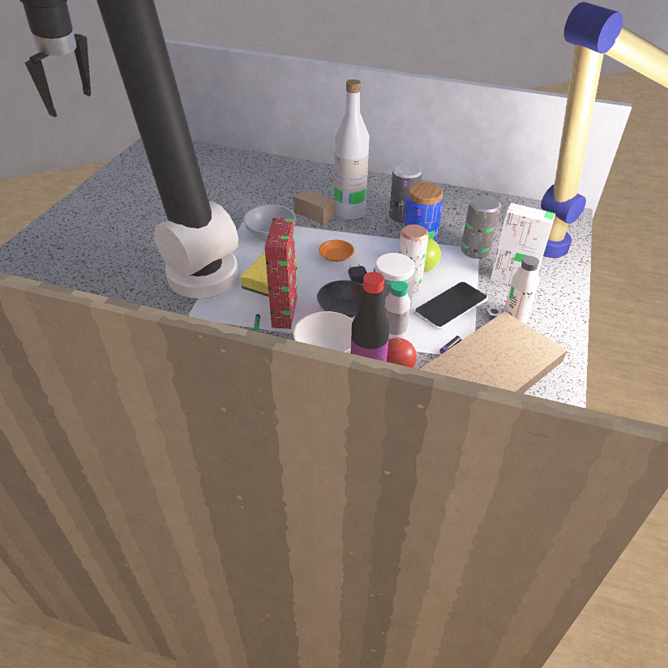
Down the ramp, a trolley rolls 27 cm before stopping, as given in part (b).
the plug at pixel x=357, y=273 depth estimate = 124.6 cm
